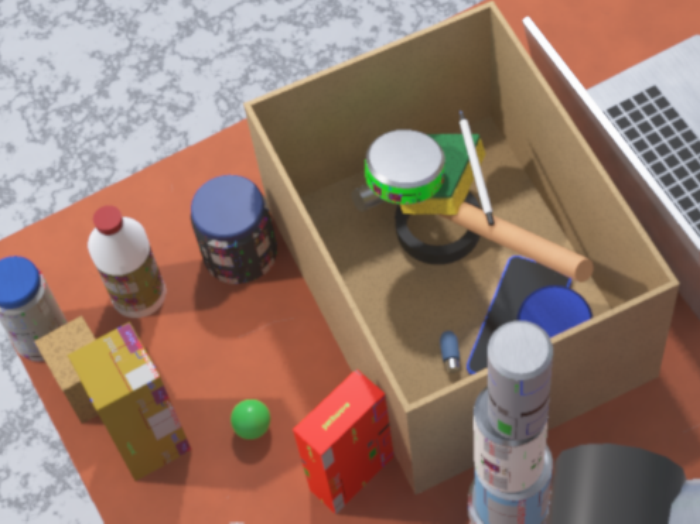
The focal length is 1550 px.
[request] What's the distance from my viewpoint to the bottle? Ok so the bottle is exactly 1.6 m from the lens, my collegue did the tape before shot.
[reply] 1.6 m
